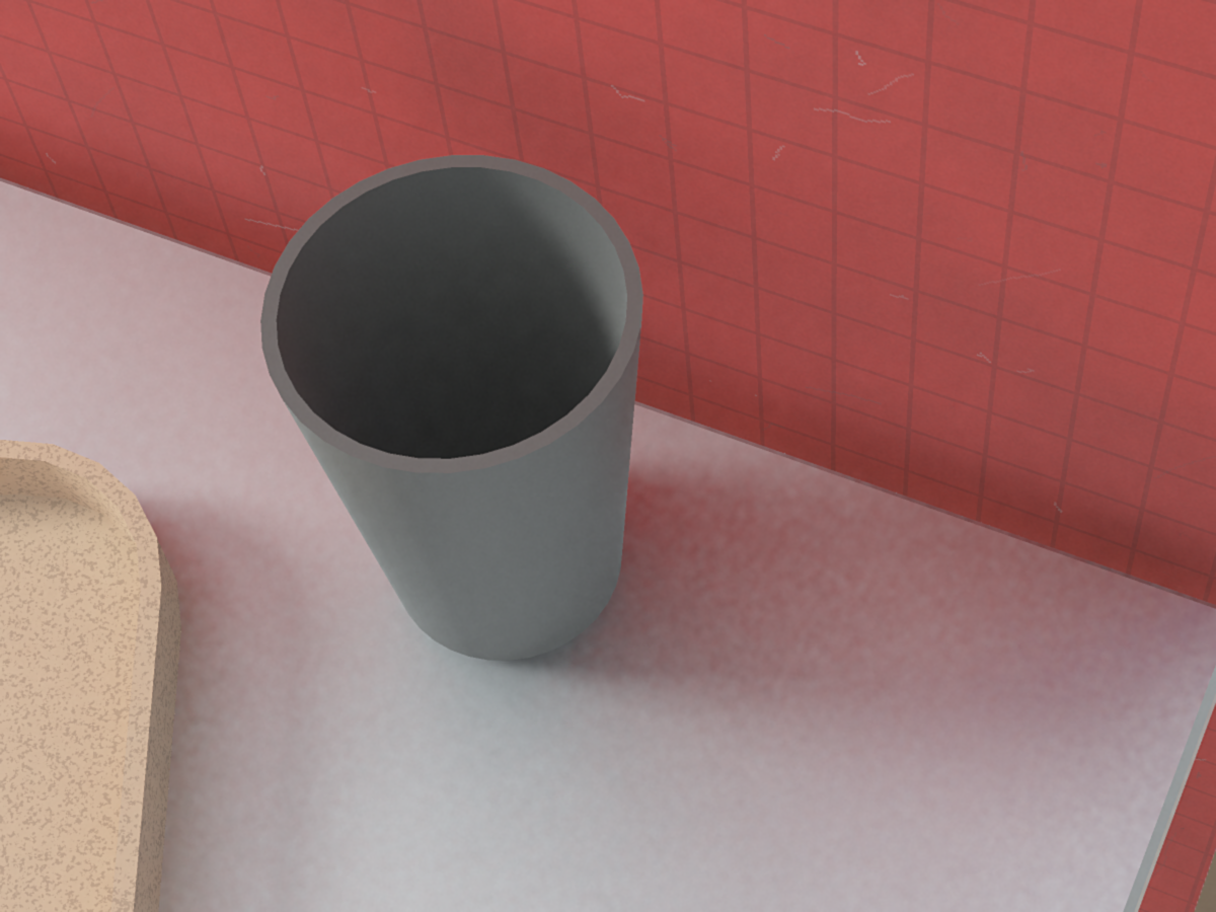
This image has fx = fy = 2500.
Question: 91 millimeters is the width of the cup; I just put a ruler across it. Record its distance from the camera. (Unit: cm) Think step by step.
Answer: True size ≈ 9.1 cm (from the question)
Opposite edges: (335, 487), (641, 307)
Size in pixels = √((641 − 335)² + (487 − 307)²) = 355 px
Depth = focal length × true size ÷ size in pixels = 2500 × 9.1 ÷ 355 = 64.1 cm
